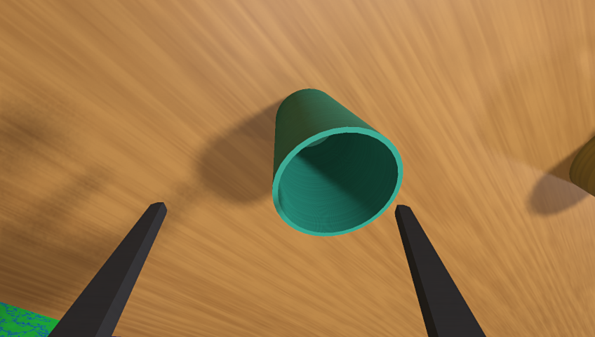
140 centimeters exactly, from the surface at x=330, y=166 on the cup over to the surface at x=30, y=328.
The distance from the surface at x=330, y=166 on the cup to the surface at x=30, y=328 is 140 centimeters.
